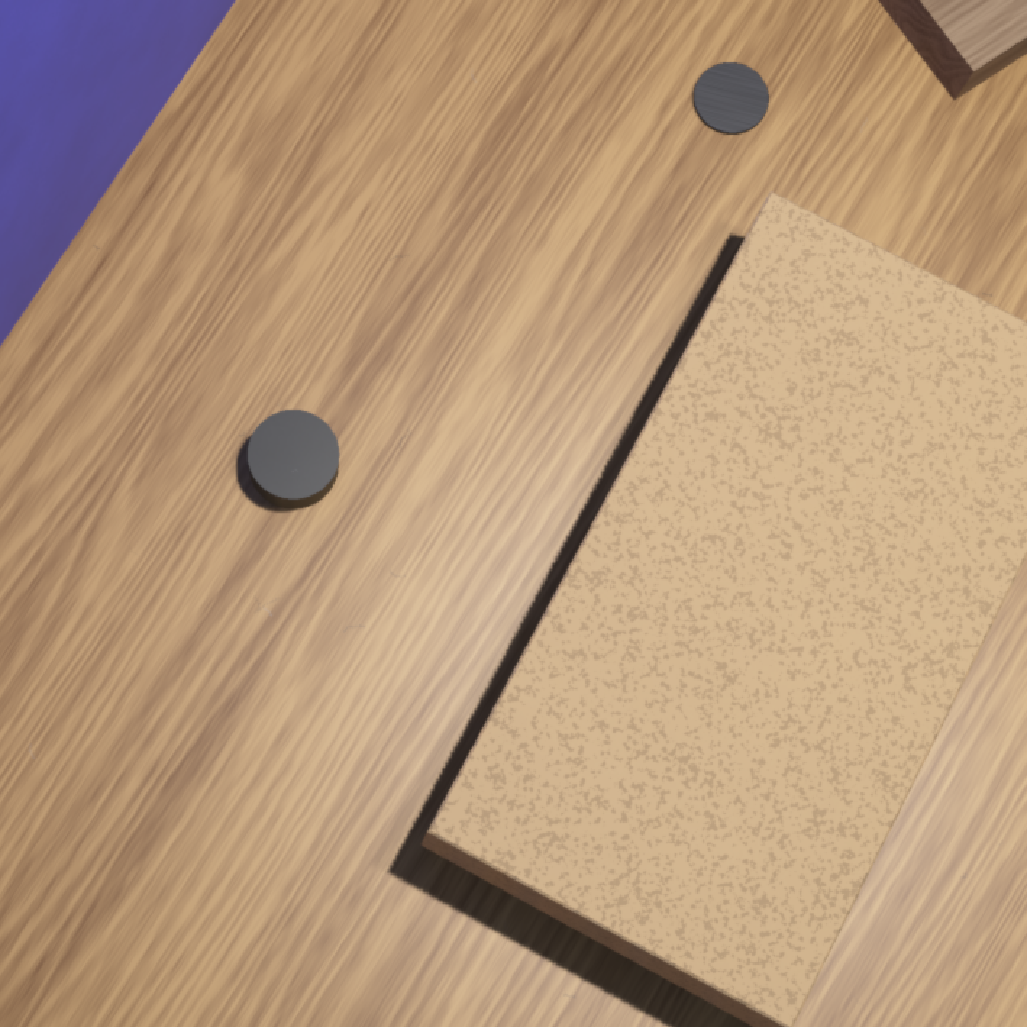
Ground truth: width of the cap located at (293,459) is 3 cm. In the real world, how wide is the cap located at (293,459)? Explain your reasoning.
Real size = 3.0 cm, as given
There's nothing to calculate: the width is 3.0 cm.
